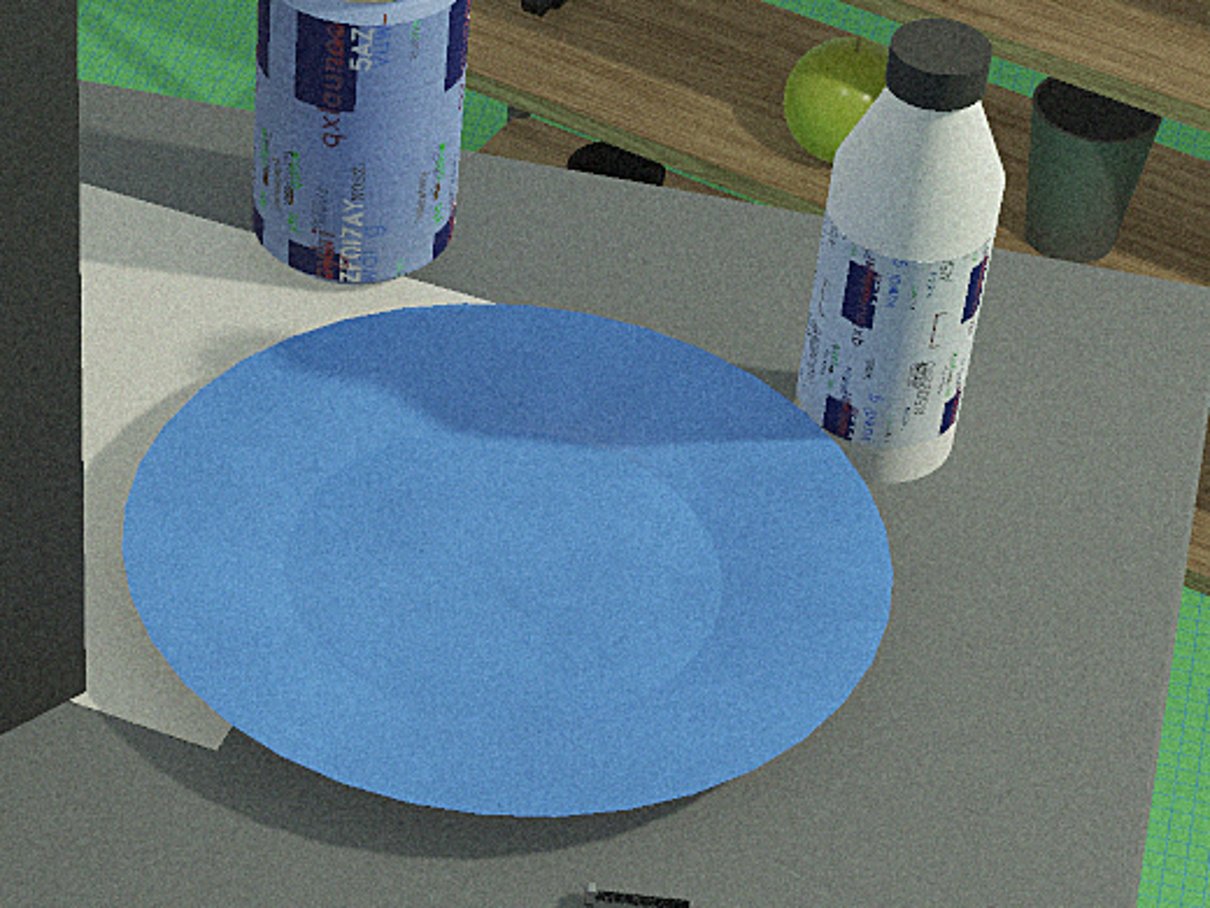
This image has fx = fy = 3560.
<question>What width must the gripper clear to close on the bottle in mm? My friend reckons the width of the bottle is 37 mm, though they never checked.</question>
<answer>~51 mm.</answer>
